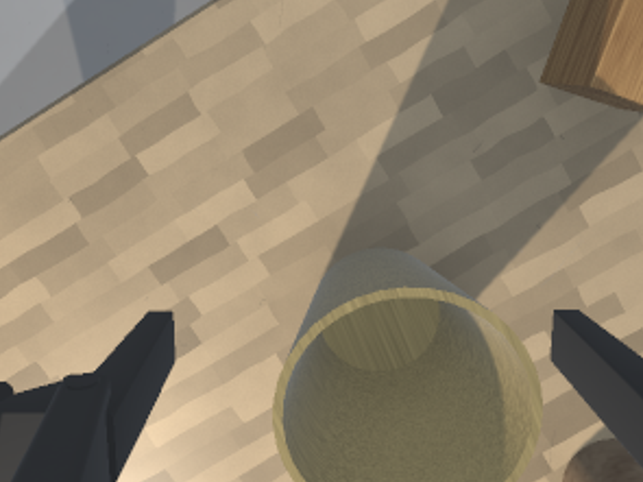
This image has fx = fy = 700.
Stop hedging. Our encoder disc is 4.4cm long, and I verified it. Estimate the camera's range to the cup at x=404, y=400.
Approximately 27.9cm.
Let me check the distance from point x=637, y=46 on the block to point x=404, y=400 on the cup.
About 15.3cm.
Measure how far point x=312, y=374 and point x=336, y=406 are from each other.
It comes to 1.6cm.
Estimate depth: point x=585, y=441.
Maybe 31.4cm.
